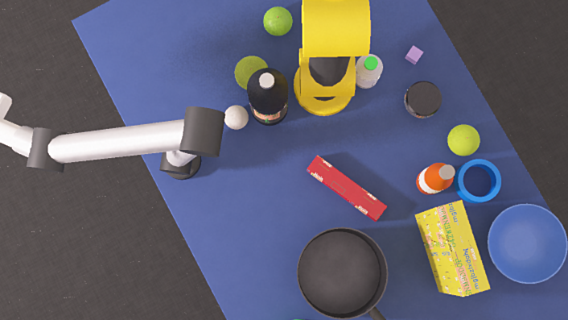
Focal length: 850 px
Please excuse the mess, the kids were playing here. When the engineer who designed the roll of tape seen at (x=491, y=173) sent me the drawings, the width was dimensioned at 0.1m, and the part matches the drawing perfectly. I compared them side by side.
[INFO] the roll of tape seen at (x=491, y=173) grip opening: 0.1m
